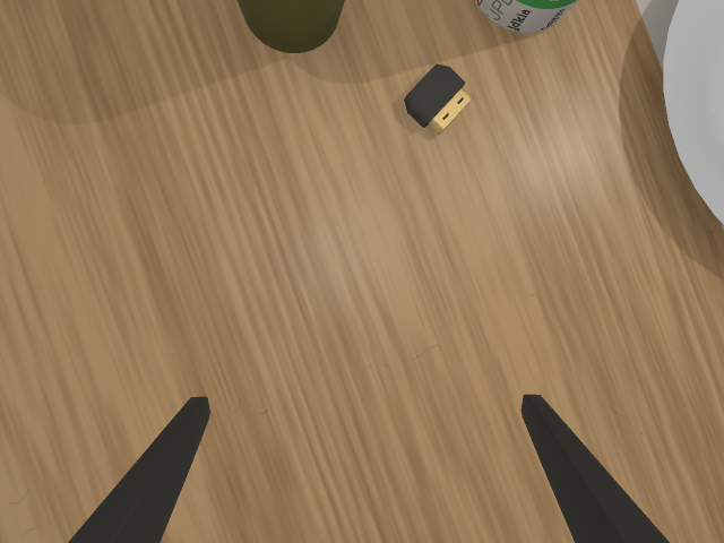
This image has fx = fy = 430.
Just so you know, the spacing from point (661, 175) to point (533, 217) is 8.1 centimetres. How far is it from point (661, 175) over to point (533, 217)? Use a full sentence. A straight line from point (661, 175) to point (533, 217) would be 8.1 centimetres long.
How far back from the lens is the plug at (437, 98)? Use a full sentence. The depth of the plug at (437, 98) is 21.9 centimetres.
